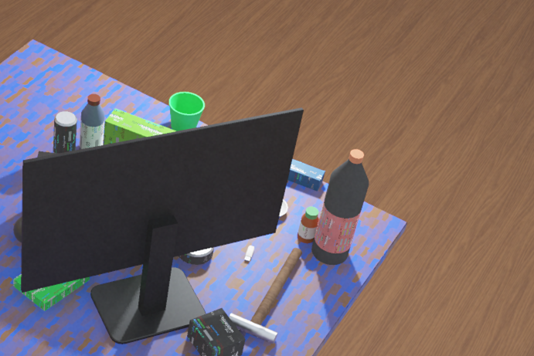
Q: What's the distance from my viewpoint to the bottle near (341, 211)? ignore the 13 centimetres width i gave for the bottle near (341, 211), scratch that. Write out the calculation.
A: True span ≈ 8.5 cm
Edges: (324, 201), (360, 212)
Span in pixels = √((360 - 324)² + (212 - 201)²) = 38 px
Focal length ≈ 1190 px
Distance from the camera = focal length × true span / span in pixels = 1190 × 8.5 / 38 = 266.2 cm
